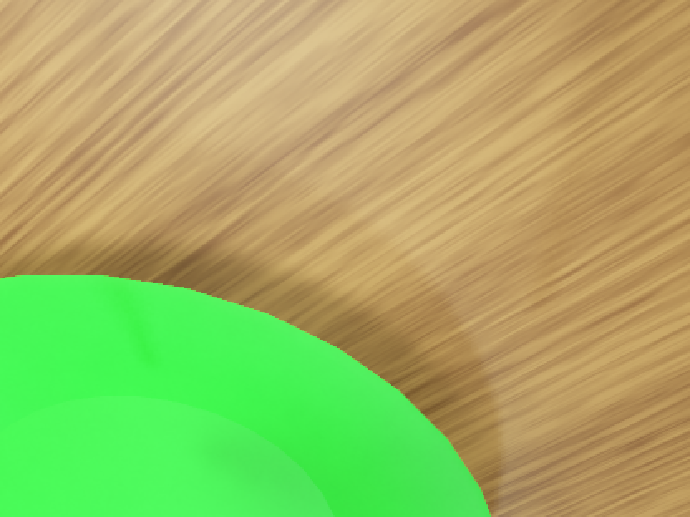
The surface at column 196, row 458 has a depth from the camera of 15.5 cm.
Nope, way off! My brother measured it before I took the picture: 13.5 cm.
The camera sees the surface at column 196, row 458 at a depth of 13.5 cm.
